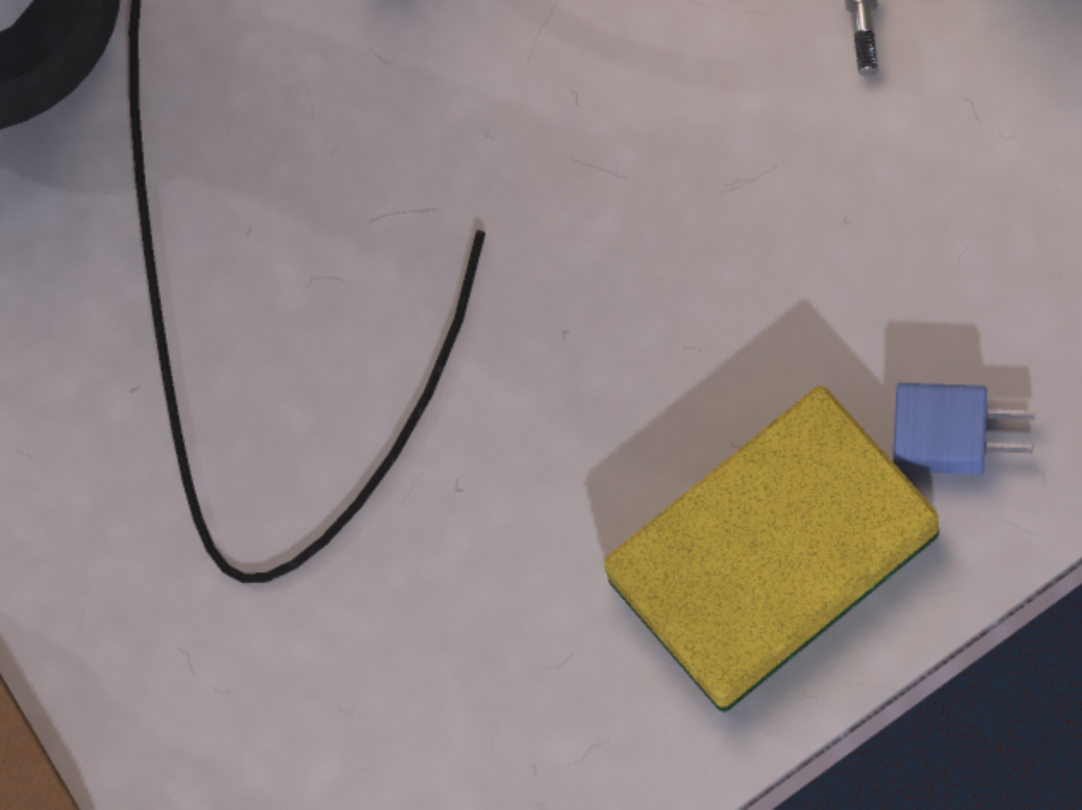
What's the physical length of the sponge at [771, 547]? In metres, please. close to 0.11 m
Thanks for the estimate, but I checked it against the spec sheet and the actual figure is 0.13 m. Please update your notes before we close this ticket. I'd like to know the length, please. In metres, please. You said it's 0.13 m.
